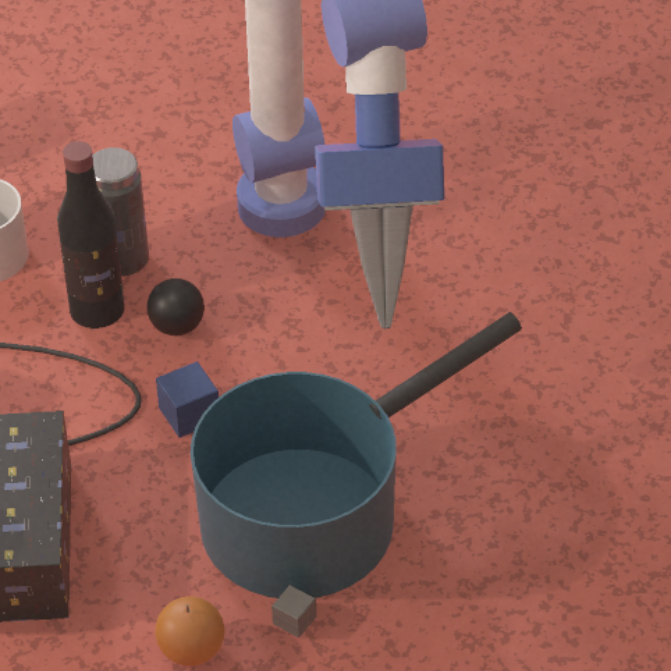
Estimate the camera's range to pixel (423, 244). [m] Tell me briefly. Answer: Somewhere near 2.81m.
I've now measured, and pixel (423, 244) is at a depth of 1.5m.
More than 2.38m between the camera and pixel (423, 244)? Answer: no
